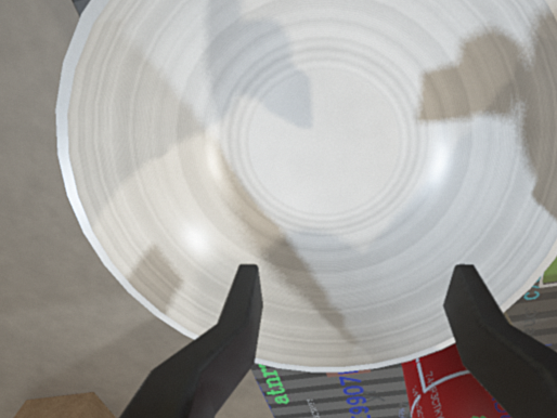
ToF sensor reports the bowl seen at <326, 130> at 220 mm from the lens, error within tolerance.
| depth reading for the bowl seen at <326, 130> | 220 mm |
